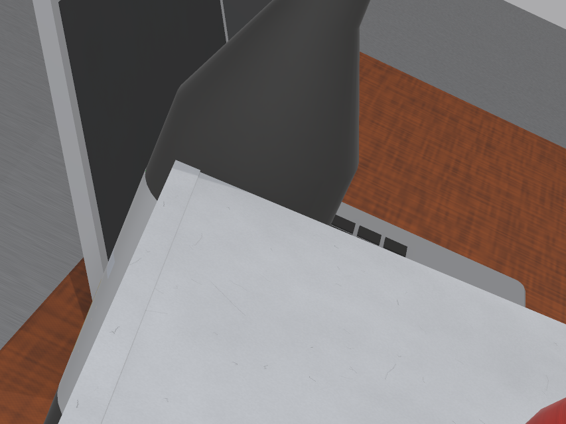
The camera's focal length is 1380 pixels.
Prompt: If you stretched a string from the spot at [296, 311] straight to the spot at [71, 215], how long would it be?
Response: roughly 195cm

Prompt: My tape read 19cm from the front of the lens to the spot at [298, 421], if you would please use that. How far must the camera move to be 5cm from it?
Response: 14cm

